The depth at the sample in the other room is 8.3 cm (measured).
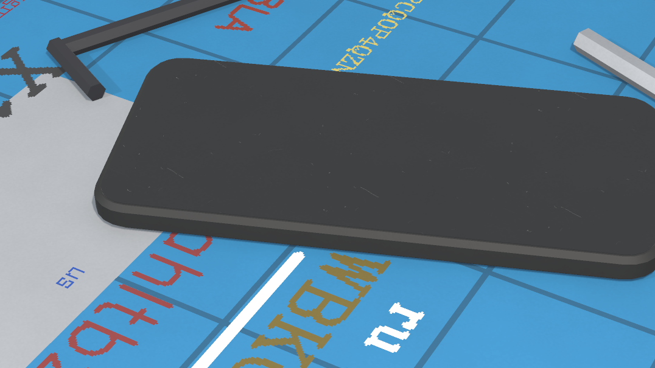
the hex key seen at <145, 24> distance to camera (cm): 47.1
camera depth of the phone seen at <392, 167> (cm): 40.5
